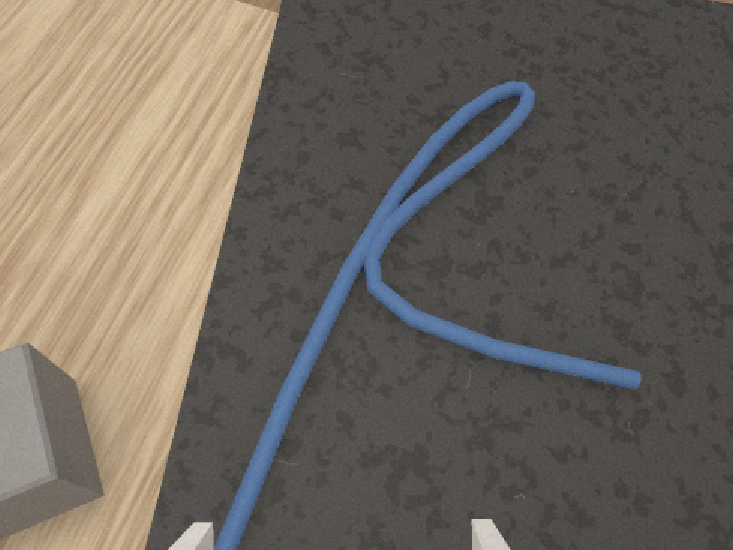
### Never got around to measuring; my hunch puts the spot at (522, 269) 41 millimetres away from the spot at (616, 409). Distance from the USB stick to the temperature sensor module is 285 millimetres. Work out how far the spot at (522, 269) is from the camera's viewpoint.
Its depth is about 235 millimetres.

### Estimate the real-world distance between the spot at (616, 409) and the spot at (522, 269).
Approximately 61 millimetres.

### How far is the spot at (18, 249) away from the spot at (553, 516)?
209 millimetres or so.

